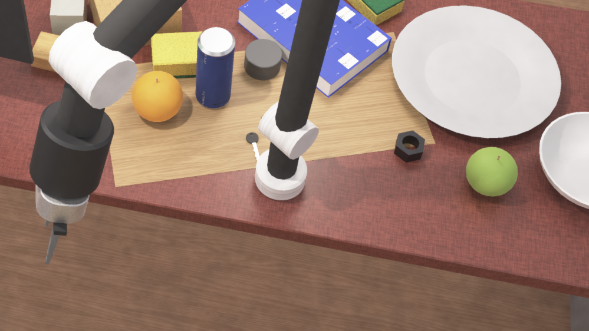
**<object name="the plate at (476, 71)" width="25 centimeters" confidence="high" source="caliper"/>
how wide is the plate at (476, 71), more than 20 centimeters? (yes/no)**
Yes

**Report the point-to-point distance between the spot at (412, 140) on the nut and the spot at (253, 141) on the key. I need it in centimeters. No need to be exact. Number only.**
23

